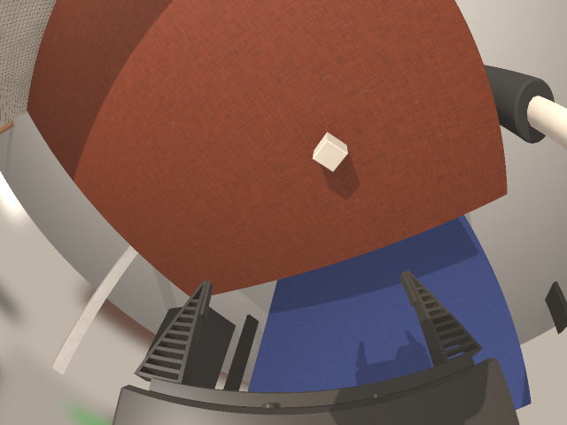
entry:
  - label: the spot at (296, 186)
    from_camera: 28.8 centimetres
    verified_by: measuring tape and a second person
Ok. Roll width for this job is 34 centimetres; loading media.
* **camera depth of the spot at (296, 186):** 28.8 centimetres
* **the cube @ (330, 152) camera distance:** 22.5 centimetres
